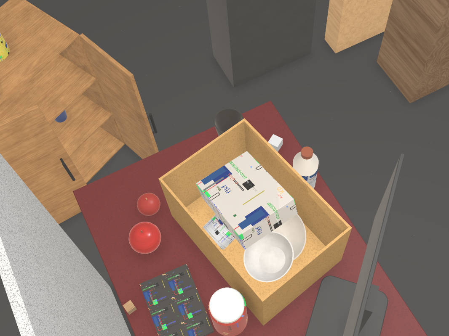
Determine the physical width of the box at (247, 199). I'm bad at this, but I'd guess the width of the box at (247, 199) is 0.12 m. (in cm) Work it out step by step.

Distance from the camera ≈ 136.1 cm
Edges: (220, 219), (272, 177)
Span in the image = √((272 − 220)² + (219 − 177)²) = 67 px
Focal length ≈ 590 px
Real span = distance from the camera × span in the image ÷ focal length = 136.1 × 67 ÷ 590 = 15.5 cm
